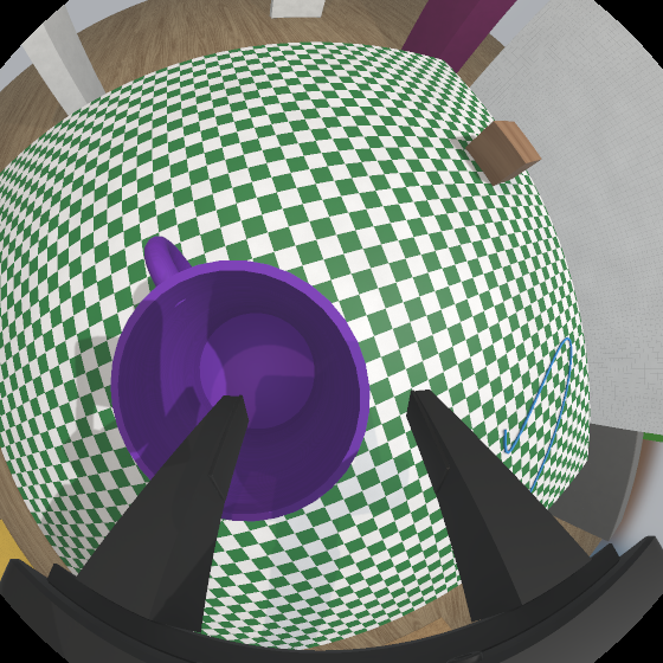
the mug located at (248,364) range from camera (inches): 6.1
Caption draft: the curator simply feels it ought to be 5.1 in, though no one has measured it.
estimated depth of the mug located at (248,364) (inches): 6.1
